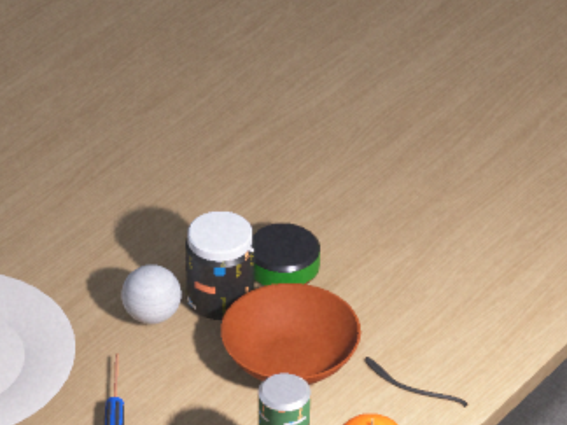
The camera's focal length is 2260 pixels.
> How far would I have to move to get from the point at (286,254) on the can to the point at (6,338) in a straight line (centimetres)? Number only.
33
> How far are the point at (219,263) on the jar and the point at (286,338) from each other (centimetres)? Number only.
12
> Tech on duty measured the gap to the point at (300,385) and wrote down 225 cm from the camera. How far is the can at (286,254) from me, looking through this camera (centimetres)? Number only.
254
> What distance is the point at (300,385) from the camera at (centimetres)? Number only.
225
